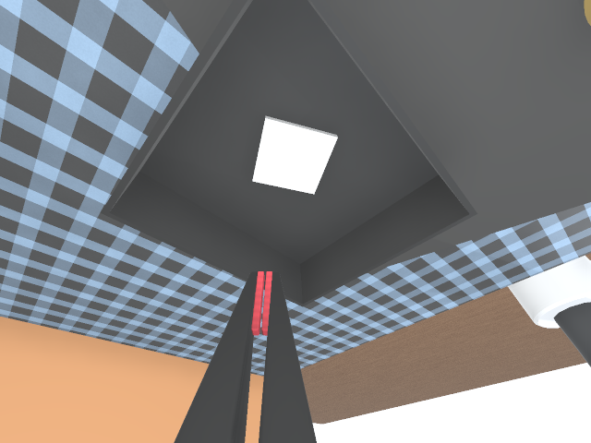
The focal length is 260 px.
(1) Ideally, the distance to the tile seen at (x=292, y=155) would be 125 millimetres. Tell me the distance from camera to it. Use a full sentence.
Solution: The tile seen at (x=292, y=155) sits 166 millimetres from the camera.
